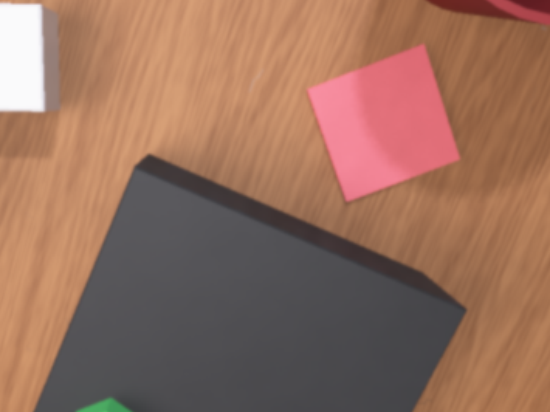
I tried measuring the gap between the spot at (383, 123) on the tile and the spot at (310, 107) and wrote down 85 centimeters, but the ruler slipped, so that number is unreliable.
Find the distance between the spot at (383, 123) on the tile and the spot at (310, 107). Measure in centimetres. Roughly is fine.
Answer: 3
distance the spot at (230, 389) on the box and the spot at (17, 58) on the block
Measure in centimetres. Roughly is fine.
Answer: 15
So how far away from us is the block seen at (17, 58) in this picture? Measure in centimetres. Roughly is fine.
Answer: 26
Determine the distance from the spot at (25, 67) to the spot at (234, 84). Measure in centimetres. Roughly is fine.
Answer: 9
